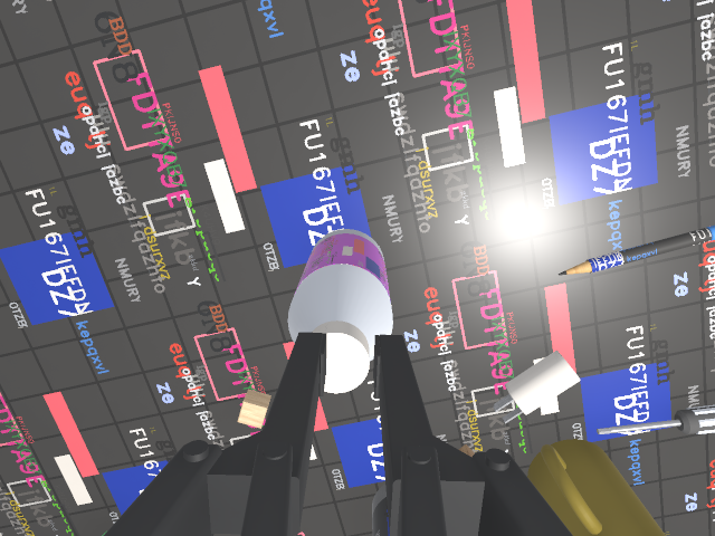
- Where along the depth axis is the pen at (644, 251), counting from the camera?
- I'd say 0.341 m.
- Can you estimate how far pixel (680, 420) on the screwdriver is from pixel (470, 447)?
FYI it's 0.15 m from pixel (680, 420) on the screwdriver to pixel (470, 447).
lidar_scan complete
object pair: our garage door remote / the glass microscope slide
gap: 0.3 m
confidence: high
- That's given as 0.15 m.
